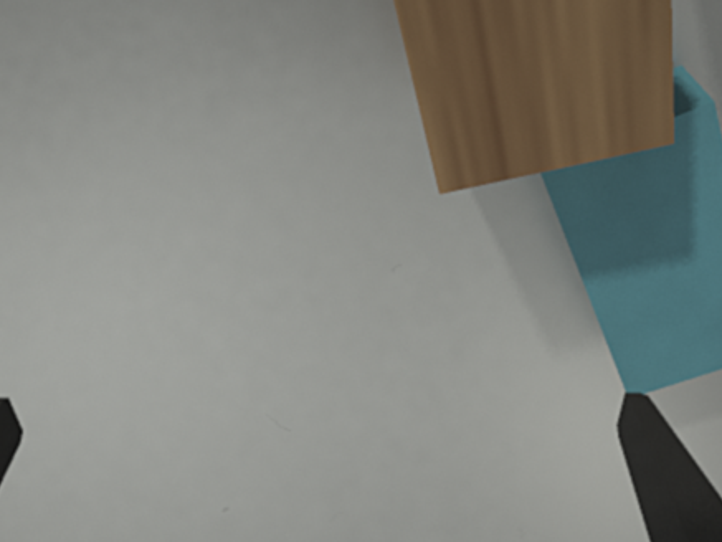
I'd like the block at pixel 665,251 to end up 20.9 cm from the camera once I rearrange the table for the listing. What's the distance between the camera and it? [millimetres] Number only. 205
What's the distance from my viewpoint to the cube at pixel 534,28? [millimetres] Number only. 145
